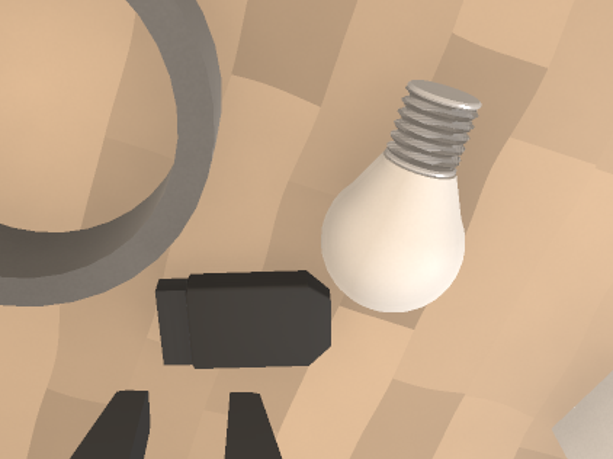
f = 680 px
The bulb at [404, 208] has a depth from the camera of 0.146 m.
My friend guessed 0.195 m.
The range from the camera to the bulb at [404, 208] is 0.146 m.
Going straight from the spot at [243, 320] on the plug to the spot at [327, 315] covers 0.022 m.
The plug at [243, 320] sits 0.179 m from the camera.
